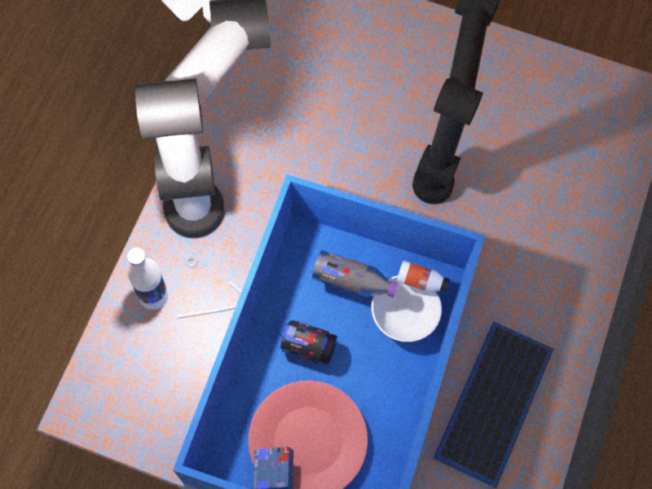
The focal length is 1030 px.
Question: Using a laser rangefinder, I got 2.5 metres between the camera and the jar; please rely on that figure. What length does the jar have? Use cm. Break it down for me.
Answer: Distance from the camera = 250.0 cm (your figure)
Endpoints: (284, 334), (333, 350)
Size in the image = sqrt((333 - 284)^2 + (350 - 334)^2) = 52 px
Actual size = distance from the camera * size in the image / focal length = 250.0 * 52 / 1030 = 12.6 cm
